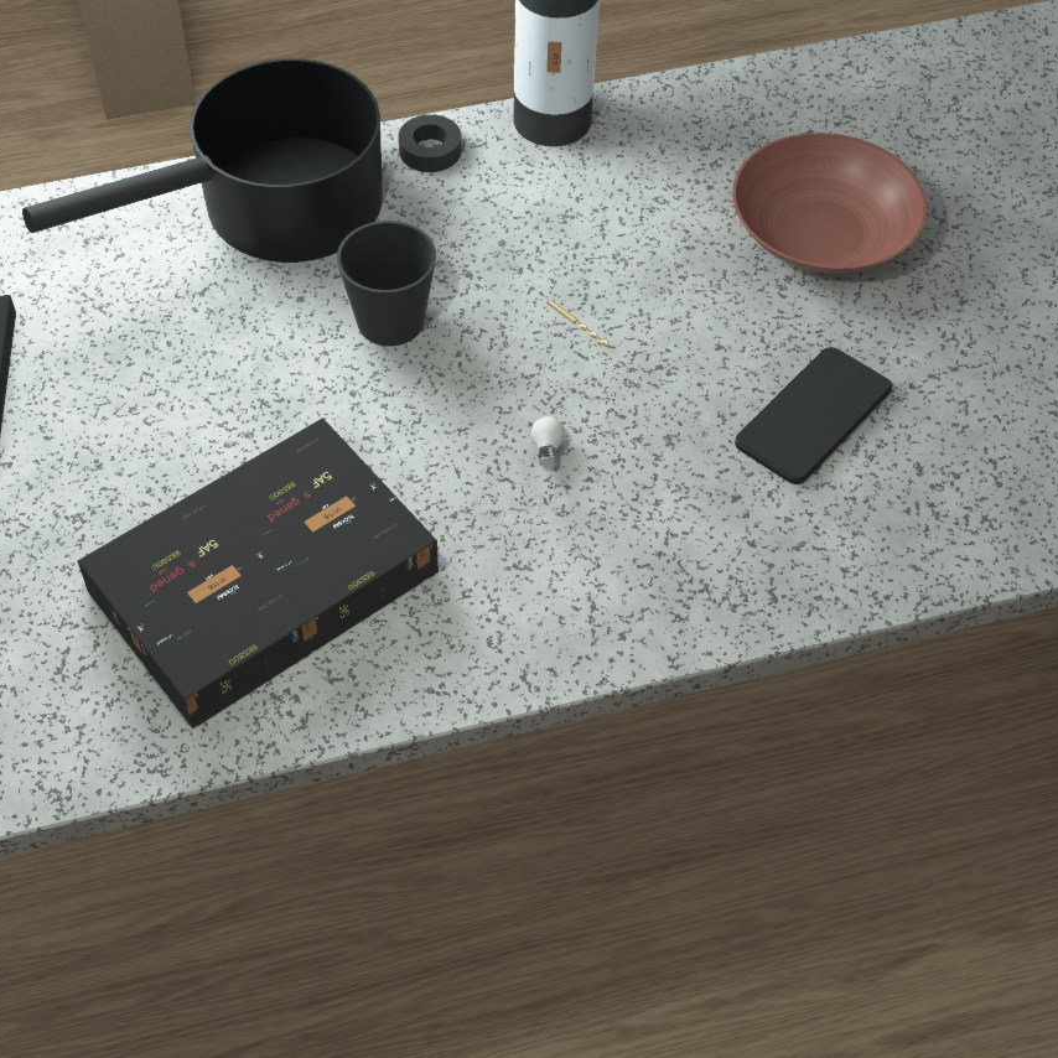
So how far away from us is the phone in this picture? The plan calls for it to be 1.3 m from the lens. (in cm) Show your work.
Real size: about 7.1 cm
Edges: (785, 386), (842, 443)
Apparent size = sqrt((842 - 785)^2 + (443 - 386)^2) = 81 px
Focal length: about 1690 px
Distance from the camera = focal length * real size / apparent size = 1690 * 7.1 / 81 = 148.1 cm
